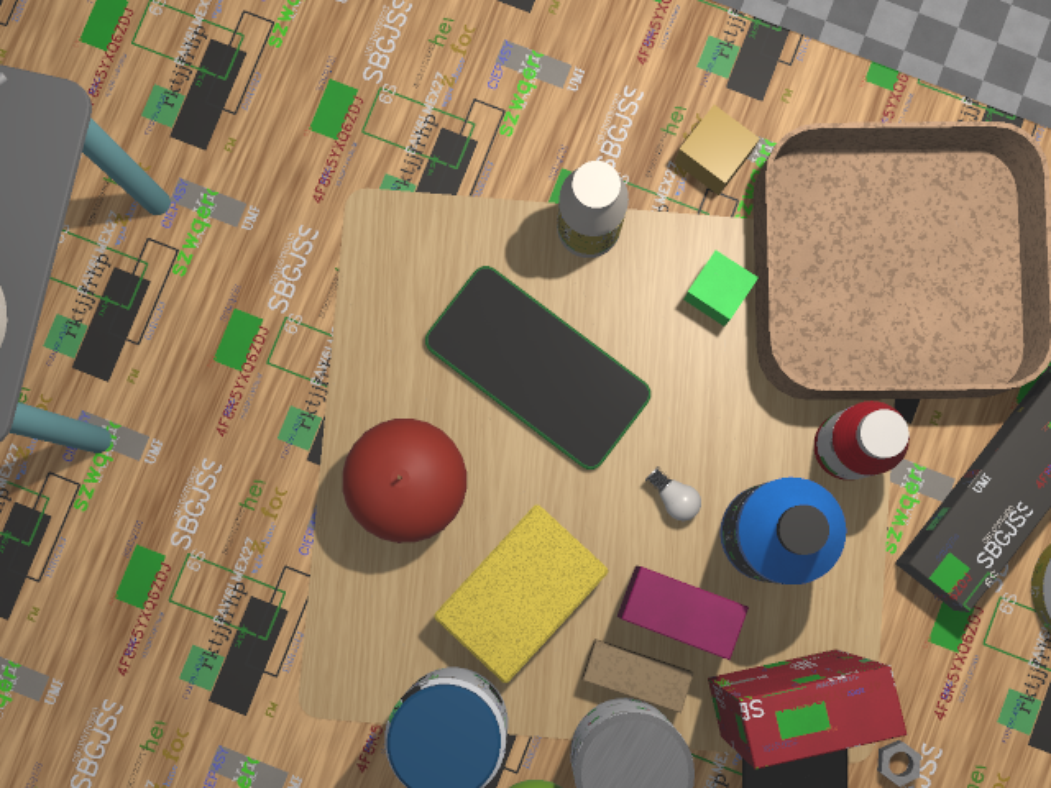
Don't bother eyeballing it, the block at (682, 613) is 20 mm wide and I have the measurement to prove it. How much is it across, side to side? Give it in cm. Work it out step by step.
Real span = 2.0 cm, as given
No estimate is needed, so the answer is 2.0 cm.
